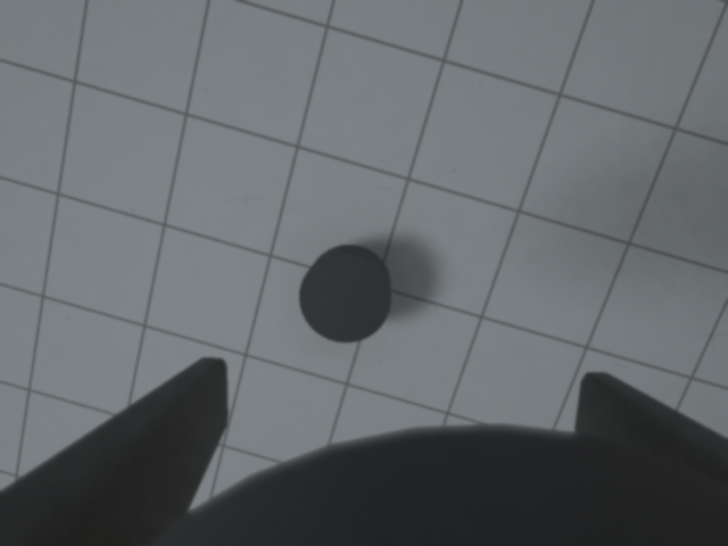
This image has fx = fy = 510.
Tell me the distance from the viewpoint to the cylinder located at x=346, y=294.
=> approximately 0.198 meters
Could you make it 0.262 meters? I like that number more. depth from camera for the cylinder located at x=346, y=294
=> approximately 0.198 meters
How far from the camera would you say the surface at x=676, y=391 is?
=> approximately 0.222 meters
